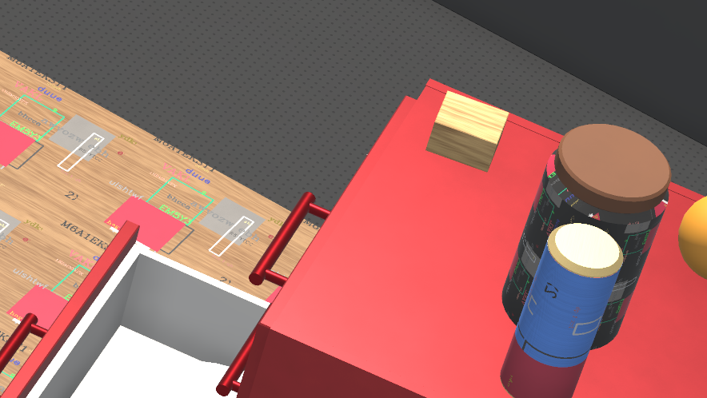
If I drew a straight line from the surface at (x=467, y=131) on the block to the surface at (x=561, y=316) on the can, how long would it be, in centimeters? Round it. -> 27 cm
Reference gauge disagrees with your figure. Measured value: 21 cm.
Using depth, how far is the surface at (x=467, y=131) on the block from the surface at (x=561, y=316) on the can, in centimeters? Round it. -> 21 cm
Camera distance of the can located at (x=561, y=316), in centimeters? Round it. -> 207 cm
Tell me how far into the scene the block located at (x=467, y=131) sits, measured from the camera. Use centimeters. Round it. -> 225 cm
